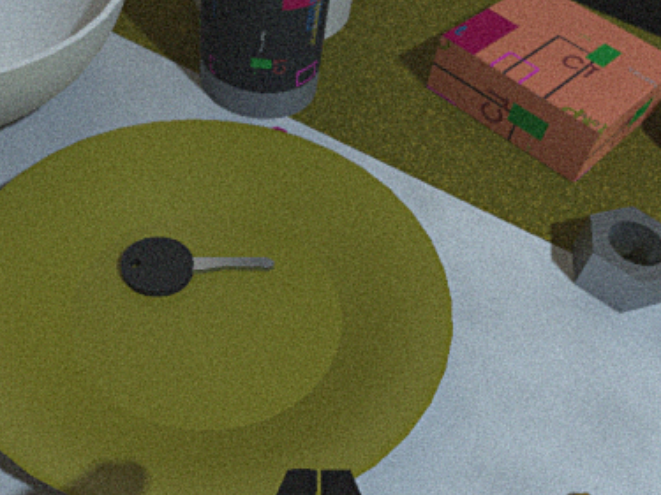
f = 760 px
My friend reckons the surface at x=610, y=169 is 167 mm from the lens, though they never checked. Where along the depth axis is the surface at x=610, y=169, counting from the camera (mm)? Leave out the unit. 378
